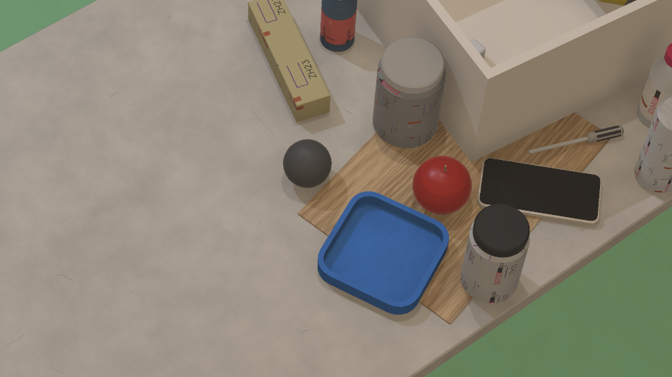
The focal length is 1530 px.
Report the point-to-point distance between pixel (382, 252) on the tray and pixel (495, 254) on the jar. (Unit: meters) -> 0.17 metres
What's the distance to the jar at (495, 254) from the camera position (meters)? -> 1.62 metres
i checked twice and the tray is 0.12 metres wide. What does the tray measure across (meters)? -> 0.12 metres
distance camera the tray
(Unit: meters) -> 1.67 metres
